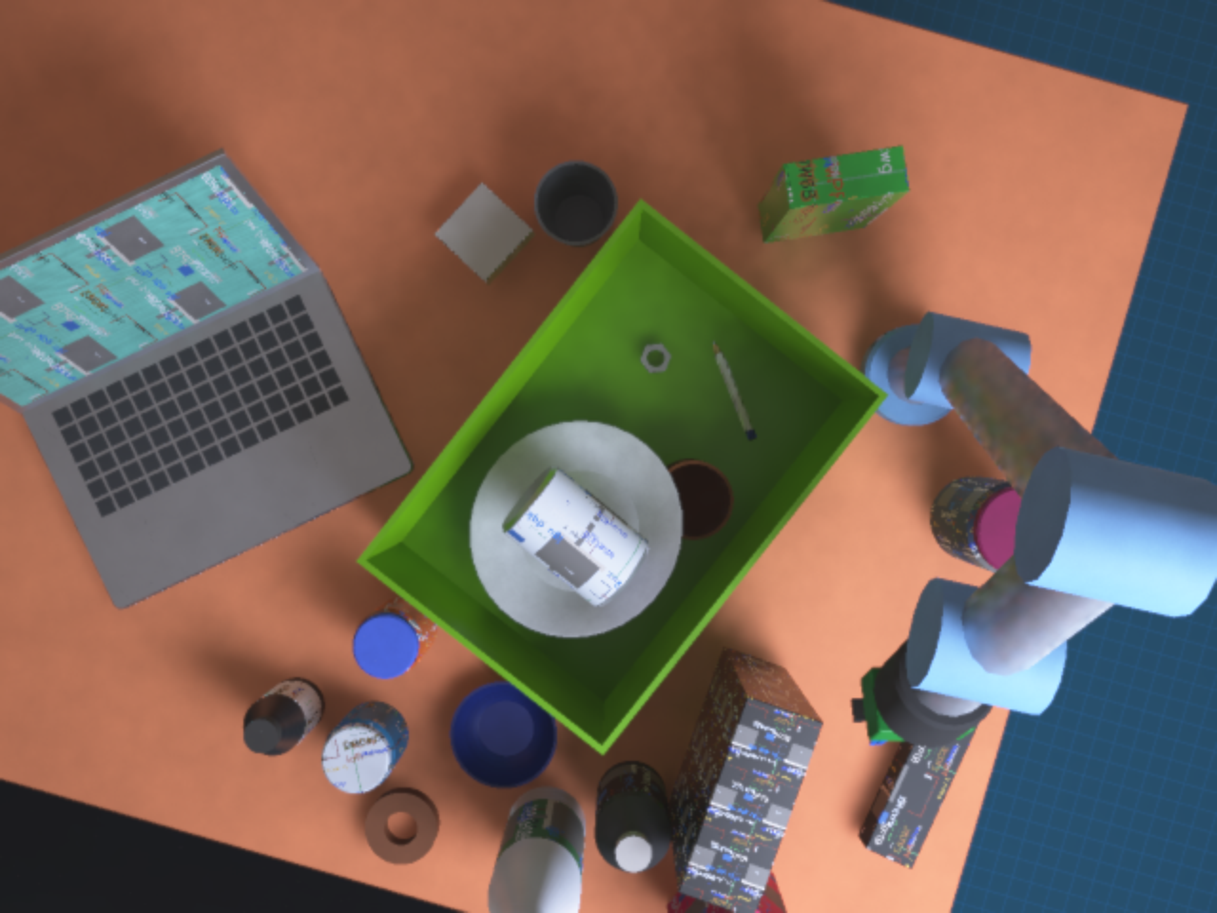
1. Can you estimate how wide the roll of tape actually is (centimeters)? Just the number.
6.9
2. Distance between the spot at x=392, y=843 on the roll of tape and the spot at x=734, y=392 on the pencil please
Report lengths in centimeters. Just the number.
54
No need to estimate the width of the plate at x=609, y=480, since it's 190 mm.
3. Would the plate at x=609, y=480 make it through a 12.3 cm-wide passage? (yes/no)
no
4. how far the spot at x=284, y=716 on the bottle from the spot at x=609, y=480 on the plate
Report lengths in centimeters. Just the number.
35.2
